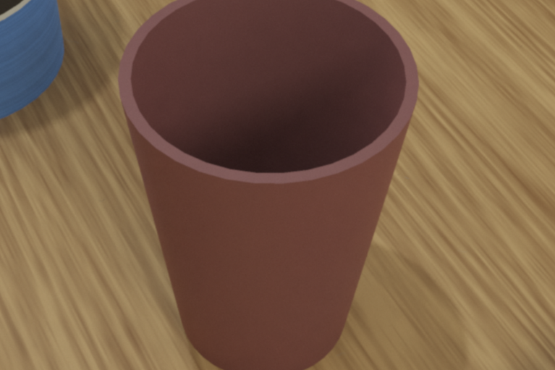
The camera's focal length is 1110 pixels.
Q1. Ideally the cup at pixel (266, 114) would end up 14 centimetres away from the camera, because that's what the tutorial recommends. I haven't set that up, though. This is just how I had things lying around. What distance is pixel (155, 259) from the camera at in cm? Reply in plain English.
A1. I'd estimate 34.3 centimetres.

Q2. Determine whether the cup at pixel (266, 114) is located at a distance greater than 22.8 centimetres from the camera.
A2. yes

